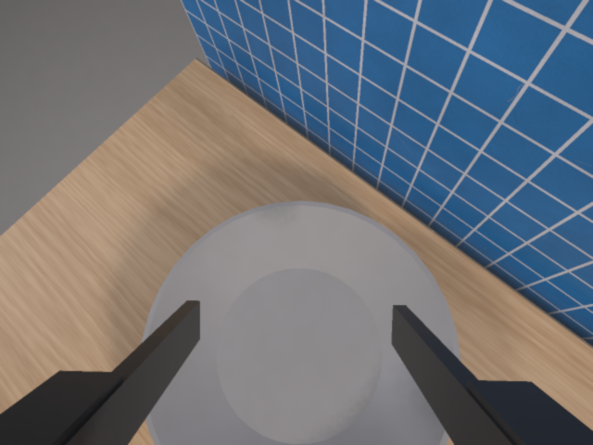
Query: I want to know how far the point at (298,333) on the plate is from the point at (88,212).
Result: Roughly 173 millimeters
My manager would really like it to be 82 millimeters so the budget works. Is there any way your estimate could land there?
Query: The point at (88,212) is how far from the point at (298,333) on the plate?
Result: Roughly 173 millimeters
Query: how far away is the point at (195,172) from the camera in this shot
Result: Roughly 276 millimeters
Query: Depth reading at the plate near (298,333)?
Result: Roughly 228 millimeters
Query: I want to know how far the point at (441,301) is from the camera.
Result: Roughly 207 millimeters
